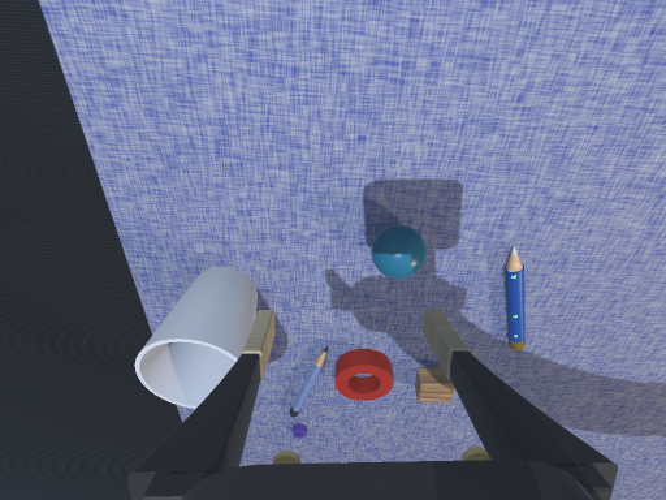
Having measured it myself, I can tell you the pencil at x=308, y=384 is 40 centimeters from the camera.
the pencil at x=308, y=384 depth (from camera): 40 centimeters
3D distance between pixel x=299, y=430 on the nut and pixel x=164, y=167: 34.4 centimeters
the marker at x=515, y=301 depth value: 32 centimeters
